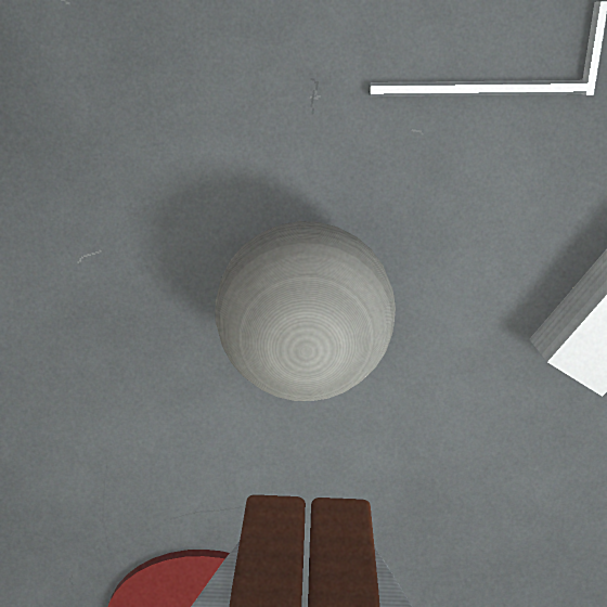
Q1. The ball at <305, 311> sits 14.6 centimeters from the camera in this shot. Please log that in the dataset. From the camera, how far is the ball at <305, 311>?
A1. 14.6 centimeters.

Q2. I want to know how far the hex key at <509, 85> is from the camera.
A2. 16.9 centimeters.

